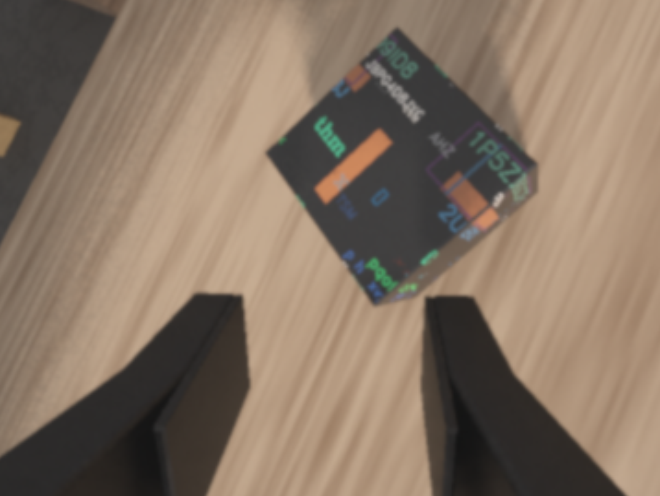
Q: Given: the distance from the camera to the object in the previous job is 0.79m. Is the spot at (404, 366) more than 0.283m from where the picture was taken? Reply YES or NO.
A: NO
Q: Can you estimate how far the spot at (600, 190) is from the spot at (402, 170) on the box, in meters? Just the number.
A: 0.082
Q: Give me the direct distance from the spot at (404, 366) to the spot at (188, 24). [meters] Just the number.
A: 0.221
